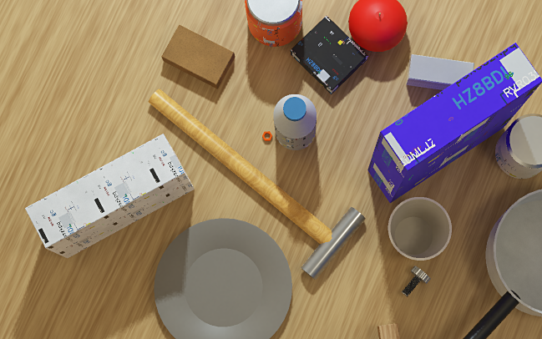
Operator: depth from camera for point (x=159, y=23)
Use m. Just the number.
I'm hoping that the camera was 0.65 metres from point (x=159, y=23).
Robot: 1.87
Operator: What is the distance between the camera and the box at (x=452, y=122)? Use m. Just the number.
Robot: 1.53
